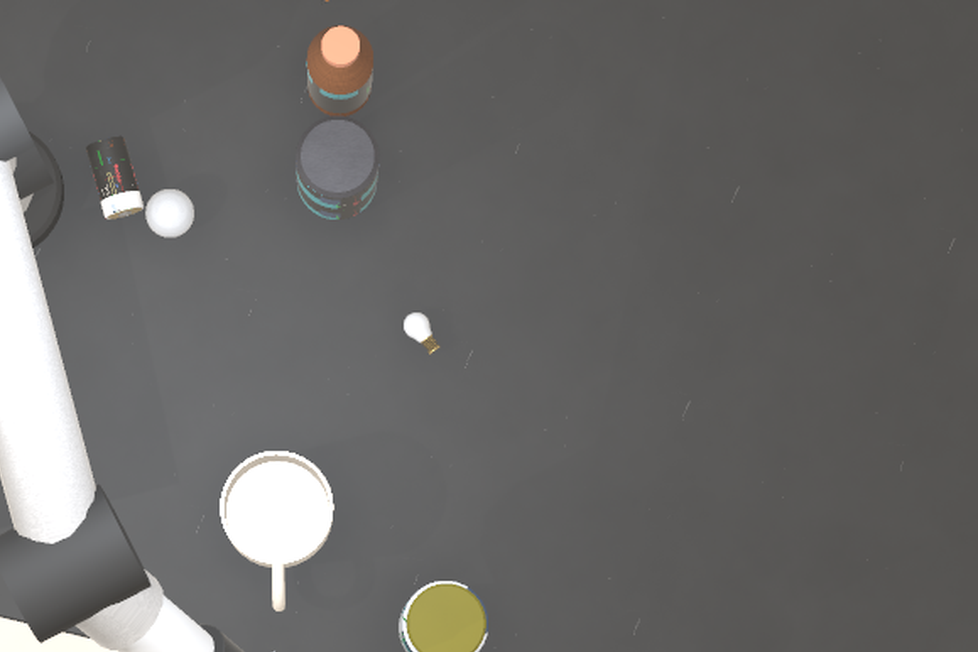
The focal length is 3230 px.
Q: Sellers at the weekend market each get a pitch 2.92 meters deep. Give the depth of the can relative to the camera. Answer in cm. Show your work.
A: Real size ≈ 6.4 cm
Edge pixels: (296, 167), (377, 167)
Apparent size = 377 - 296 = 81 px
Depth = focal length × real size / apparent size = 3230 × 6.4 / 81 = 255.2 cm
